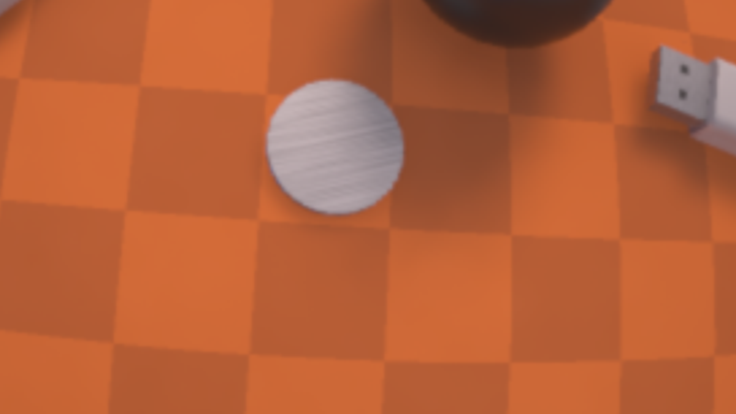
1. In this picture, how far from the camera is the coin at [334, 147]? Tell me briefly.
Approximately 0.119 m.
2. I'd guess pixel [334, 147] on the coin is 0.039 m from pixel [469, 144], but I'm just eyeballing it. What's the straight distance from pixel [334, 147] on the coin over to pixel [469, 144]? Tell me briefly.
approx 0.024 m
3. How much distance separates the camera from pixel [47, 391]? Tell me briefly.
0.105 m or so.
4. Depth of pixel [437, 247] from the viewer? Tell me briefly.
I'd estimate 0.121 m.
